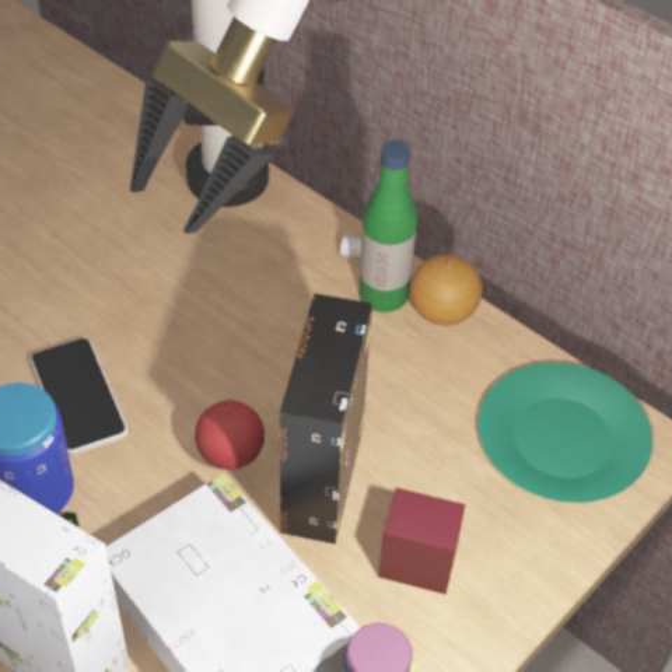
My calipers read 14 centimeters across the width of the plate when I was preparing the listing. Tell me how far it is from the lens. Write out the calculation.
Actual size ≈ 14.0 cm, as given
Edges: (481, 404), (648, 460)
Apparent size = sqrt((648 - 481)^2 + (460 - 404)^2) = 176 px
Focal length ≈ 1330 px
Depth = focal length * actual size / apparent size = 1330 * 14.0 / 176 = 105.8 cm
